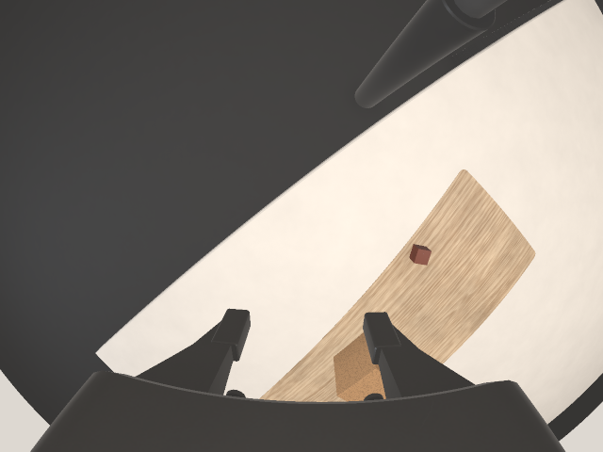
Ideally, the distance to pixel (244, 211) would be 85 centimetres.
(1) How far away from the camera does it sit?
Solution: 109.2 centimetres
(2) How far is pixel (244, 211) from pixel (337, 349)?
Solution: 79.7 centimetres
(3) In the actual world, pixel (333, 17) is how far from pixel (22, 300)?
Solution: 273 centimetres
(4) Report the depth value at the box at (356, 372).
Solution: 32.1 centimetres
